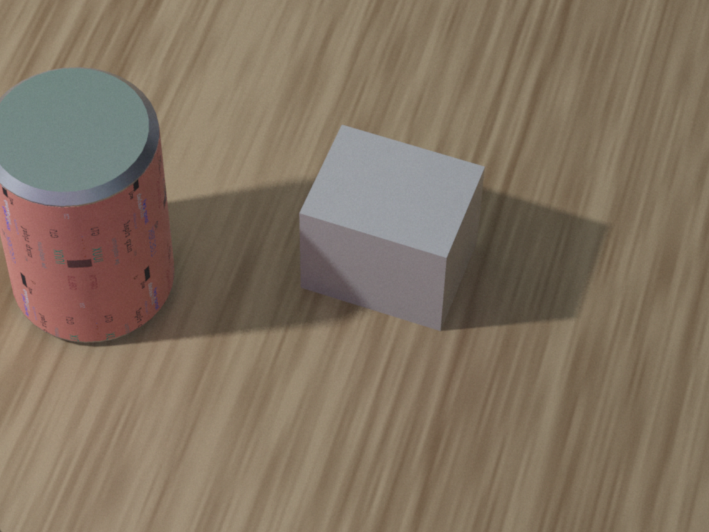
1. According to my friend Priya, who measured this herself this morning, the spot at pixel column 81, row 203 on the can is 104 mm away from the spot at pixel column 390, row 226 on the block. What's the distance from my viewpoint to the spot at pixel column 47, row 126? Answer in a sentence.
The camera is 631 mm from the spot at pixel column 47, row 126.
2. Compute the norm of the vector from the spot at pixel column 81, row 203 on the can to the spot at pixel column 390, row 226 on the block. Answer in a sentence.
No need to estimate: it's 104 mm.
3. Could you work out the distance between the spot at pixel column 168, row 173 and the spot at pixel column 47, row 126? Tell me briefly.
Straight line: 99 mm.
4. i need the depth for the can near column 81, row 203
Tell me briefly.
618 mm from the camera.
